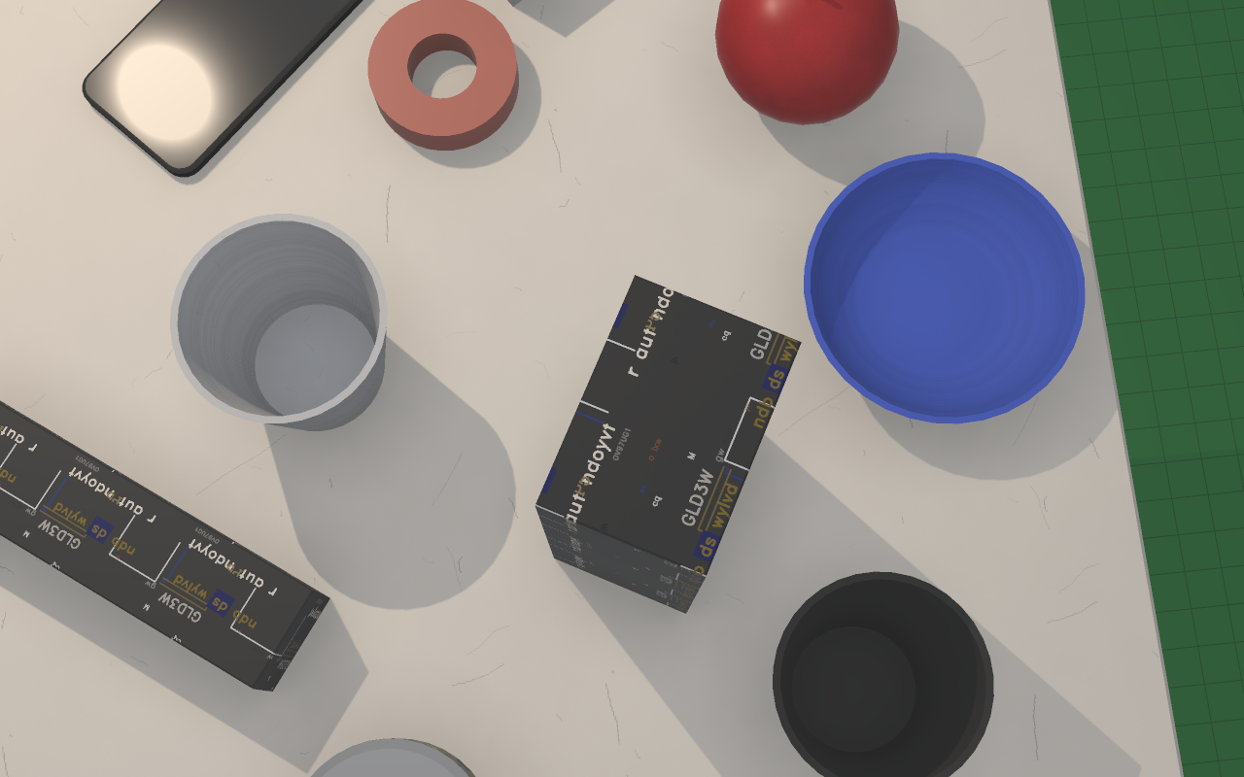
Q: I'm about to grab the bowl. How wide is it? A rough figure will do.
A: 5 inches
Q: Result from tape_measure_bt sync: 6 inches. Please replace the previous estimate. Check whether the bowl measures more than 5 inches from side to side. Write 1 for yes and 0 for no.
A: 1
